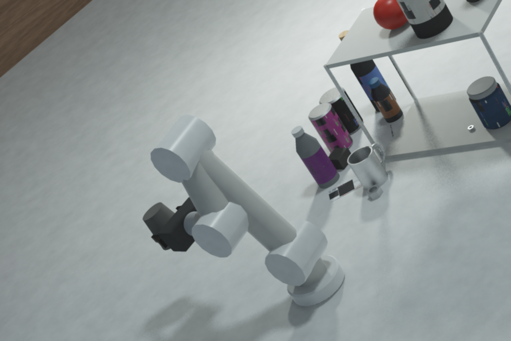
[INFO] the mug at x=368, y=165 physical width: 0.08m
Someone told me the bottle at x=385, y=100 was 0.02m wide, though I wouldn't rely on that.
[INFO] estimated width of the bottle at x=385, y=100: 0.05m
